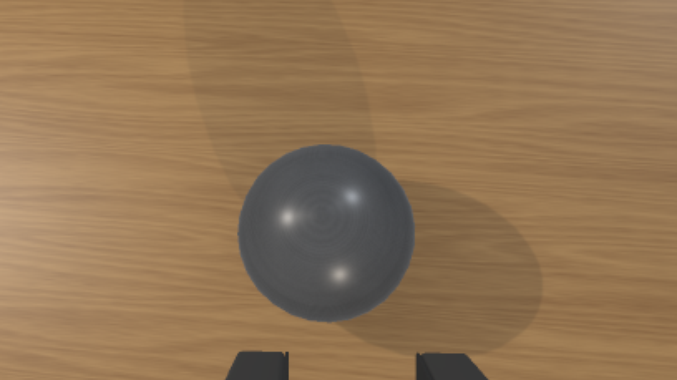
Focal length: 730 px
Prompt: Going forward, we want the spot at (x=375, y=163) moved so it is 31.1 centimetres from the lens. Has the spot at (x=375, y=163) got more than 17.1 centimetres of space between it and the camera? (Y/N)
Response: Y

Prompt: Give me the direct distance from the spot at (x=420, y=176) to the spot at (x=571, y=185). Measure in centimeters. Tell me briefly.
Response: About 6.3 centimetres, straight-line.

